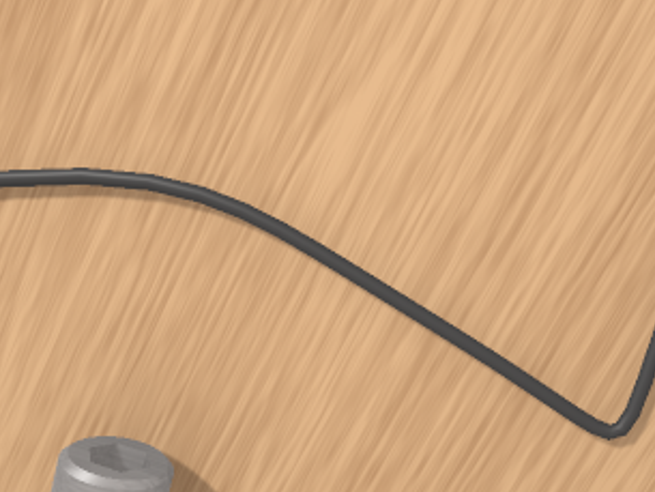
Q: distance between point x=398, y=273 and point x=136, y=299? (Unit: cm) 7.8 cm
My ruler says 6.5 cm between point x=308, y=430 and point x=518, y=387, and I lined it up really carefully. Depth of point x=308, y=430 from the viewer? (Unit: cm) 23.6 cm
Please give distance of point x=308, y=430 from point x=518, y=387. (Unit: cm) 6.5 cm
